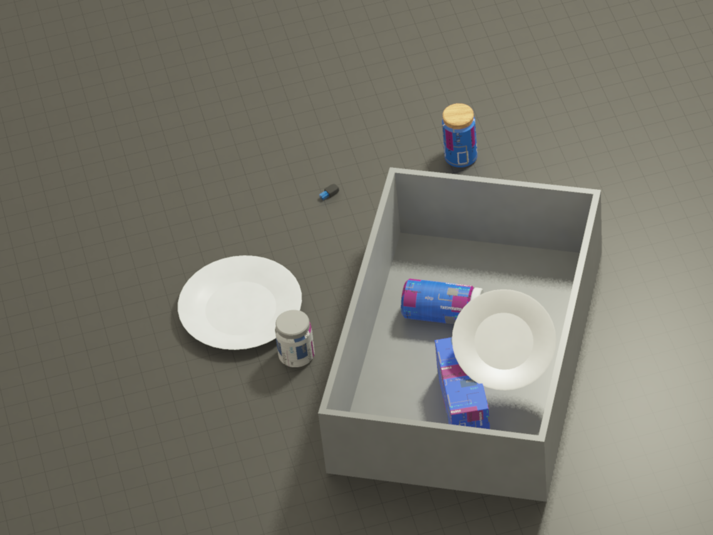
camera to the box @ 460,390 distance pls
Looks like 16.9 feet.
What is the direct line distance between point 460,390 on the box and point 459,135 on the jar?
About 2.1 feet apart.
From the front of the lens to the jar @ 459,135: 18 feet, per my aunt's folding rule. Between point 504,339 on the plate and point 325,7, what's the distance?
3.5 feet
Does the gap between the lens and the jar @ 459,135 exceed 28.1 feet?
Nope
